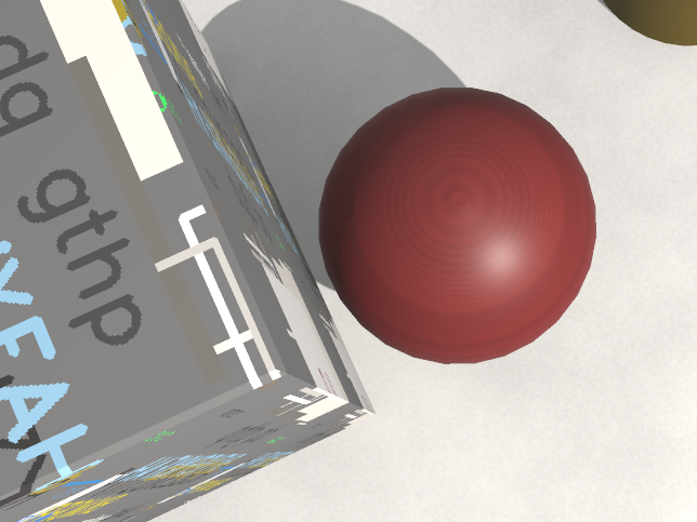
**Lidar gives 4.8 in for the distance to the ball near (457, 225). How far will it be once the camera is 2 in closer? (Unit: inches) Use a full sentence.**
It works out to 2.8 in.

